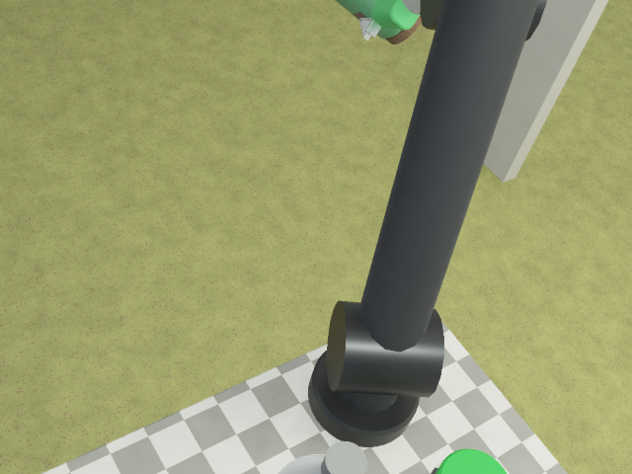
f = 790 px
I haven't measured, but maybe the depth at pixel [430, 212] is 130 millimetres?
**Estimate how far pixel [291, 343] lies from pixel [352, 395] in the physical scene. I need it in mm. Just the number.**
1197

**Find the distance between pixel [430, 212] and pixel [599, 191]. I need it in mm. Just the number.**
2222

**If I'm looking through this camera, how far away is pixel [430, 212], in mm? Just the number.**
719

